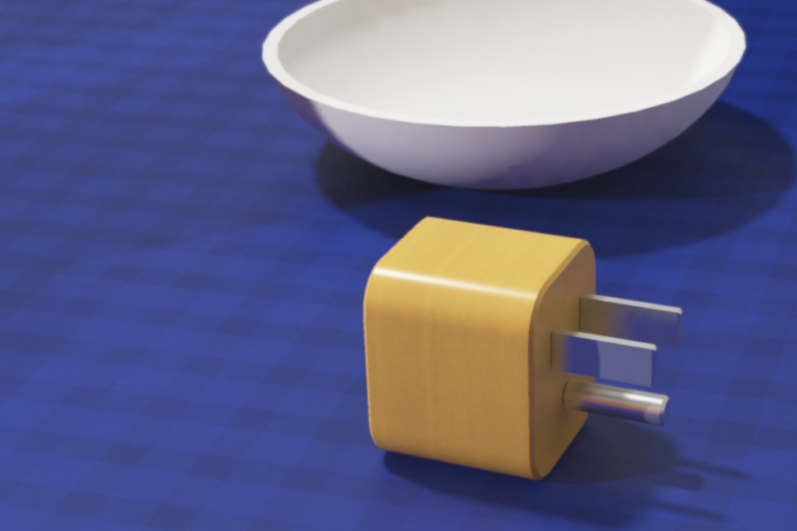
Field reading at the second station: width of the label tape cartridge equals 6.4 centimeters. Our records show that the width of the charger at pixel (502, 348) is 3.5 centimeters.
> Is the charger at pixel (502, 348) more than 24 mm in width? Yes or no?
Yes.
